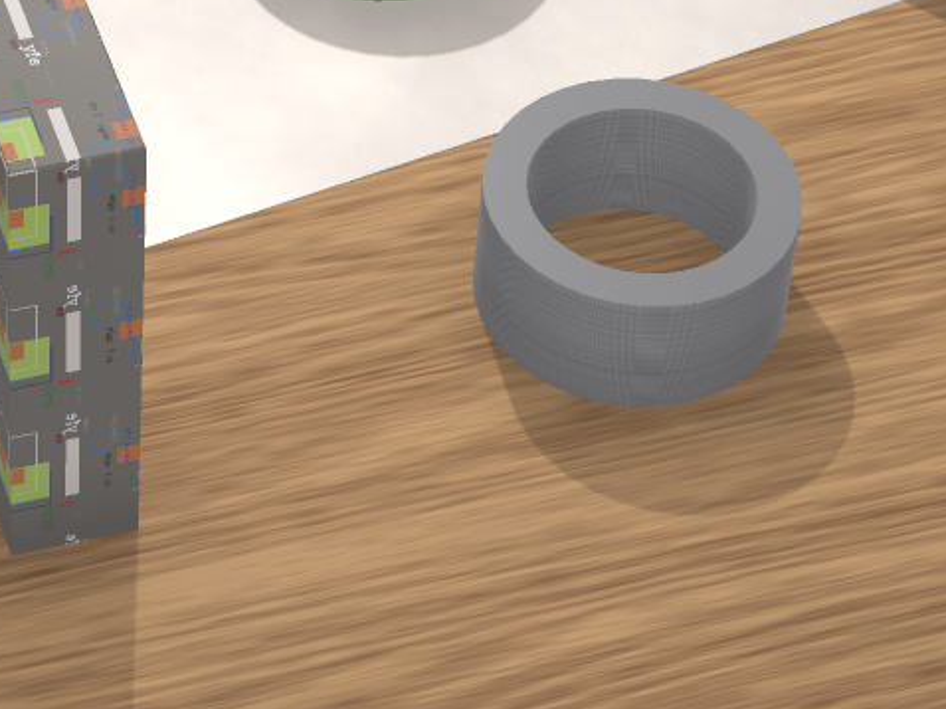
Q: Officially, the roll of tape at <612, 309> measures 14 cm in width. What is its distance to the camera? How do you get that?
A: Real span = 14.0 cm (as stated)
Endpoints: (480, 220), (791, 264)
Span in pixels = sqrt((791 - 480)**2 + (264 - 220)**2) = 314 px
Focal length ~ 4480 px
Depth = focal length * real span / span in pixels = 4480 * 14.0 / 314 = 199.7 cm
